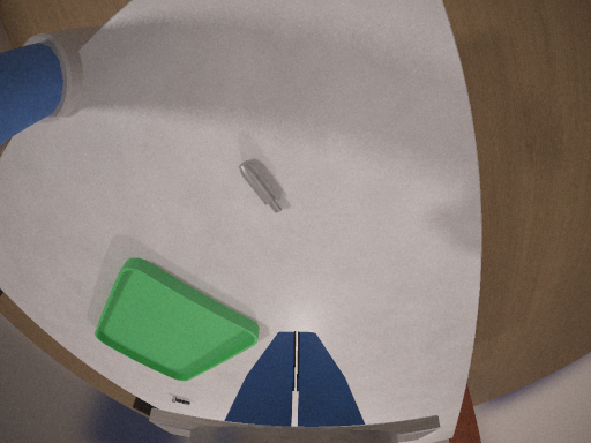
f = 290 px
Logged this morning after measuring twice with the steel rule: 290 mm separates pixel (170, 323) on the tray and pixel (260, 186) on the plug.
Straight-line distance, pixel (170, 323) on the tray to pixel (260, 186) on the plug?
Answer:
290 mm
